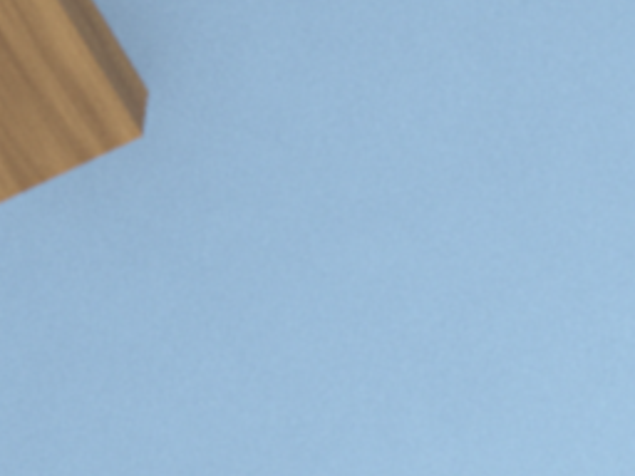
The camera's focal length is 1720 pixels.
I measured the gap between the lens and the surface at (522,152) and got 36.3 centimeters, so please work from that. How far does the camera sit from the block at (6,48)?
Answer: 32.5 centimeters
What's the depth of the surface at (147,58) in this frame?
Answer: 34.9 centimeters
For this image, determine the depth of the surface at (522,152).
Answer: 36.3 centimeters
